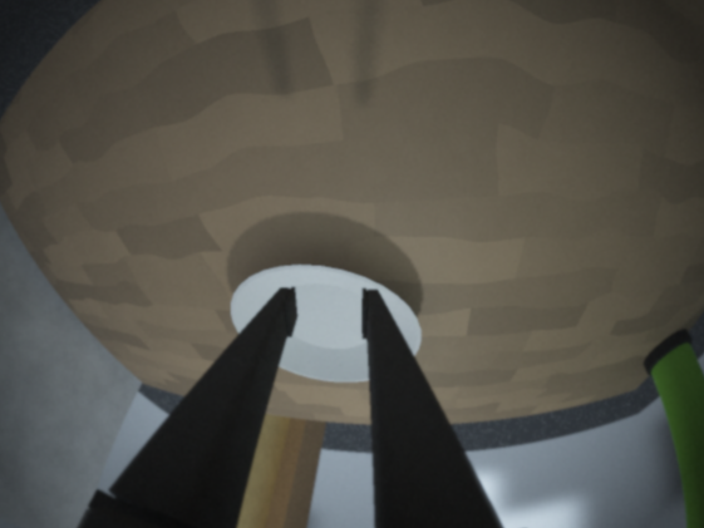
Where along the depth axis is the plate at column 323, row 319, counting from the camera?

approximately 23.8 cm

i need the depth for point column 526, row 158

approximately 13.6 cm

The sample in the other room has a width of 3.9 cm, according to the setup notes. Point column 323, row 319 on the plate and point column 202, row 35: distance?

approximately 21.7 cm

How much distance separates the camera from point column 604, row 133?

approximately 11.4 cm

